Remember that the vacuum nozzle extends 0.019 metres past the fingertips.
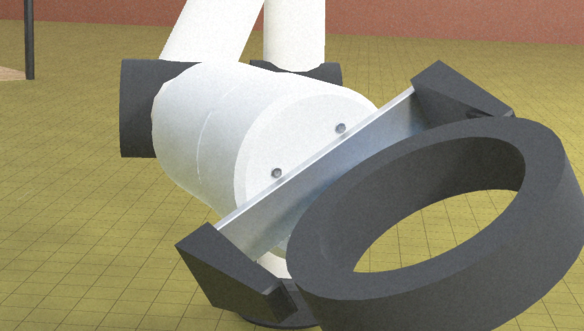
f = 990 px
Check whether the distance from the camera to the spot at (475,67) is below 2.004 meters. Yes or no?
no
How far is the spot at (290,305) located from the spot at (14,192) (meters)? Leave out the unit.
0.798
